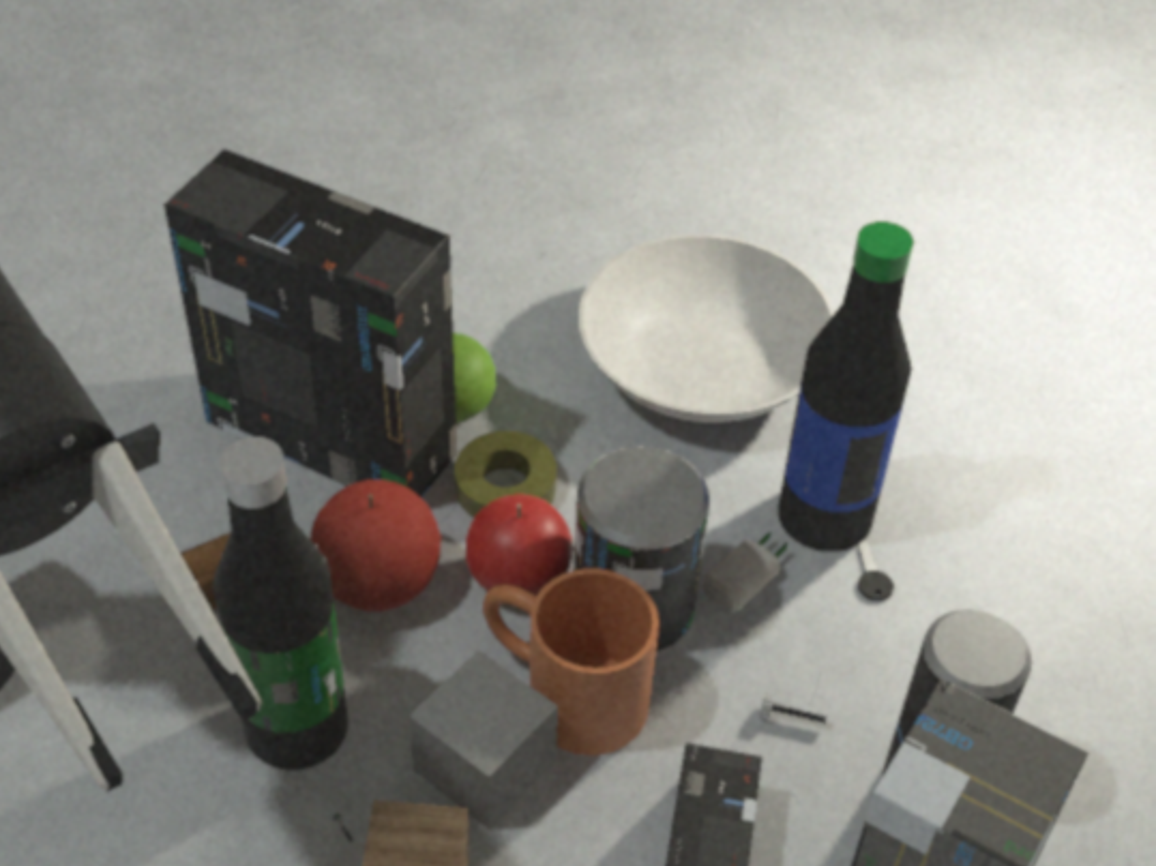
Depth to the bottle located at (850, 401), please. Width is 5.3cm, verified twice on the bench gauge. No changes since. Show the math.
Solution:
Real size = 5.3 cm, as given
Opposite edges: (803, 373), (903, 398)
Size in pixels = sqrt((903 - 803)**2 + (398 - 373)**2) = 103 px
Focal length ~ 1700 px
Distance = focal length * real size / size in pixels = 1700 * 5.3 / 103 = 87.5 cm
